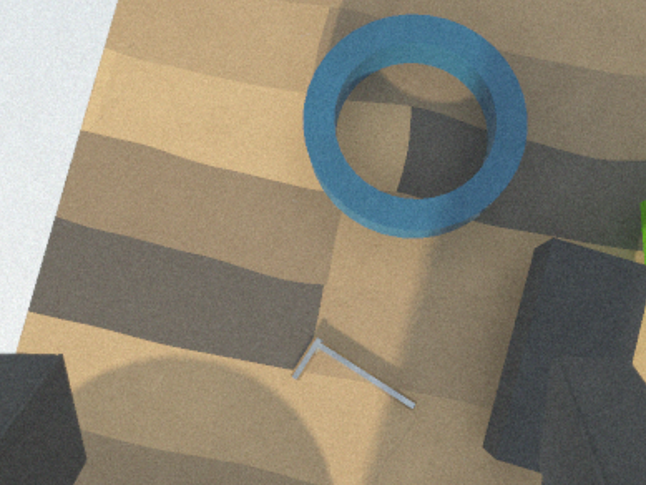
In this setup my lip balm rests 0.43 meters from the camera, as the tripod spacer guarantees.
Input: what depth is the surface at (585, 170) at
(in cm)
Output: 33.2
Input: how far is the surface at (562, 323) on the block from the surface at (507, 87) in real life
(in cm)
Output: 11.3
